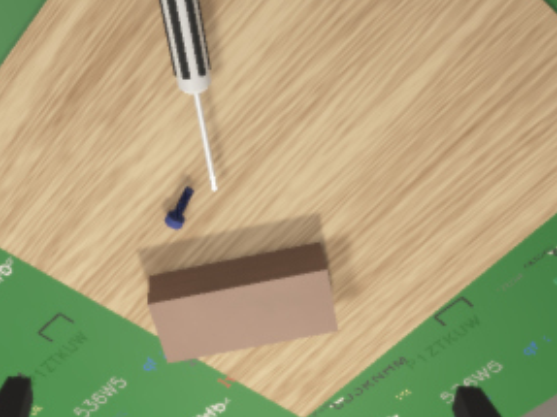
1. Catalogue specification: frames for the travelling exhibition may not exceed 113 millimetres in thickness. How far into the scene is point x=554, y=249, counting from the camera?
493 millimetres
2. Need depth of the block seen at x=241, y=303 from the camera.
453 millimetres
